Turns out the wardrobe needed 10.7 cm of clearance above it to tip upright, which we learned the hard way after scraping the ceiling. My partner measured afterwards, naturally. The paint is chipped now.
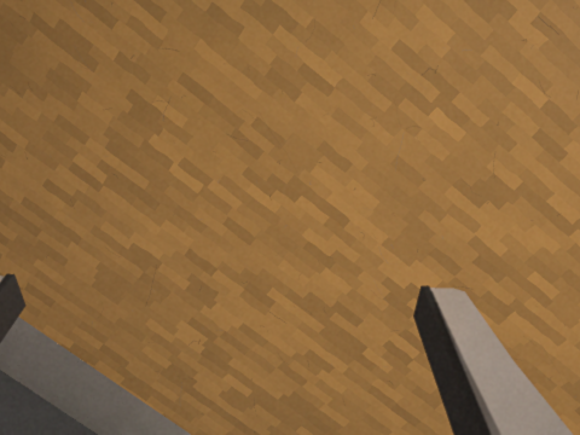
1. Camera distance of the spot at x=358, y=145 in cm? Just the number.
33.9
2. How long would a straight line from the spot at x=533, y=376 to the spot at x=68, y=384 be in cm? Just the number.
129.1
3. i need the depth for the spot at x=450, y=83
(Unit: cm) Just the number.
32.2
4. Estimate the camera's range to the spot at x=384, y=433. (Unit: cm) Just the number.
41.8
